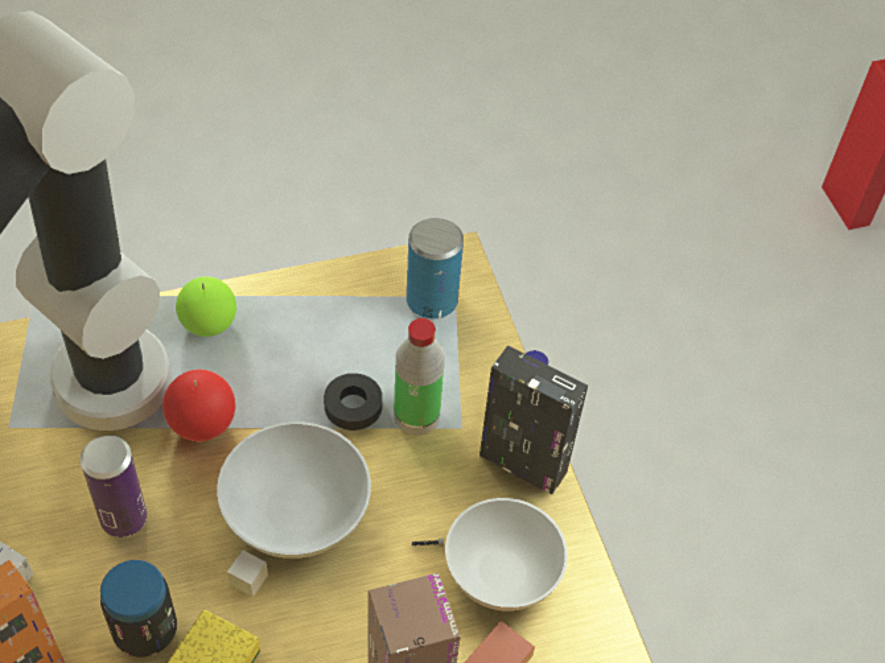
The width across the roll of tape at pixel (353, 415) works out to 0.07 m.
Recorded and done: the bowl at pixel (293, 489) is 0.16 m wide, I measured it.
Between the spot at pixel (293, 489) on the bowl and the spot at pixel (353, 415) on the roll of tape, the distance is 0.11 m.
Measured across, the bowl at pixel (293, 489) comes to 0.16 m.
